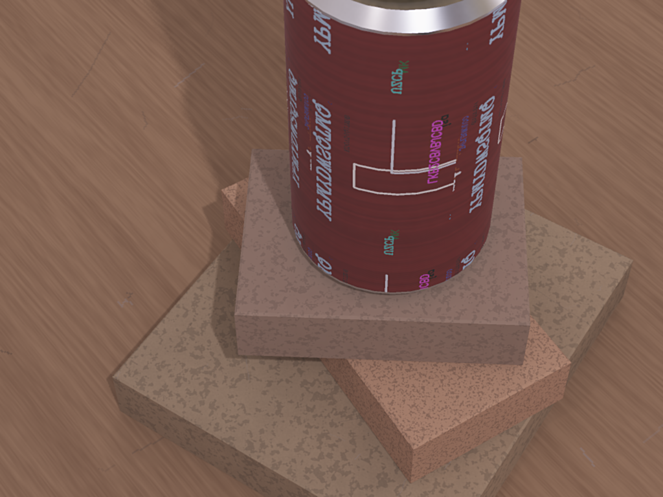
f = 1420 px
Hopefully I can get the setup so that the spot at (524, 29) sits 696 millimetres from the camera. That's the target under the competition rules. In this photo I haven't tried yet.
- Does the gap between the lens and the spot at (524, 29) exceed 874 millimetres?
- no
